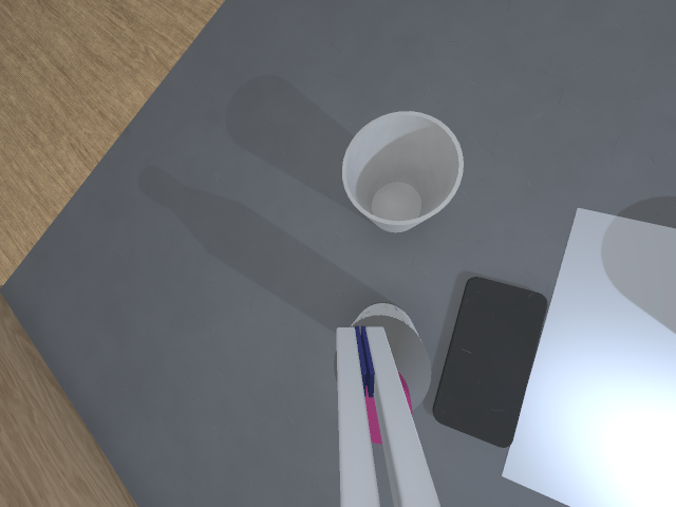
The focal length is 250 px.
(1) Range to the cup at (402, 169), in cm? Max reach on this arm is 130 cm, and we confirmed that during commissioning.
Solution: 25.3 cm.
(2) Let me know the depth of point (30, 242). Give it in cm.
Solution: 160.1 cm.
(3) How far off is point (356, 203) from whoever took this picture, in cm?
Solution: 18.4 cm.
